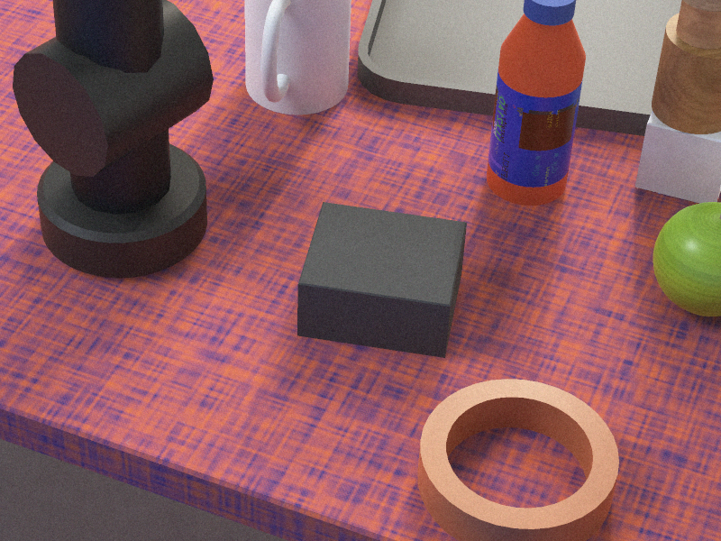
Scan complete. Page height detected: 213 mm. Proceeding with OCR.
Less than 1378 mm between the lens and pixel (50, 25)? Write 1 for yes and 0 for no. 1
